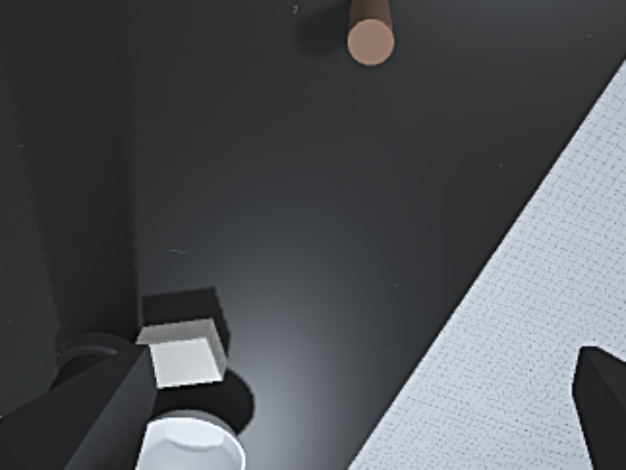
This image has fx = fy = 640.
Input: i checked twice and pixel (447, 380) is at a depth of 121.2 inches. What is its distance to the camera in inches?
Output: 121.2 inches
